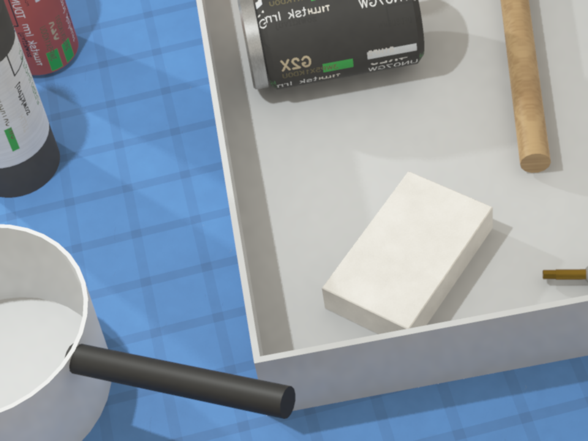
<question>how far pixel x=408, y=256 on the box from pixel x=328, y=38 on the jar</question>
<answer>0.212m</answer>
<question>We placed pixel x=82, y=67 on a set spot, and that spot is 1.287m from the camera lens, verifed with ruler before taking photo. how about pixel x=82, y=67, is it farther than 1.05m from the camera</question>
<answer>yes</answer>
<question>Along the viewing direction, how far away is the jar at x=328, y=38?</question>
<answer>1.177m</answer>
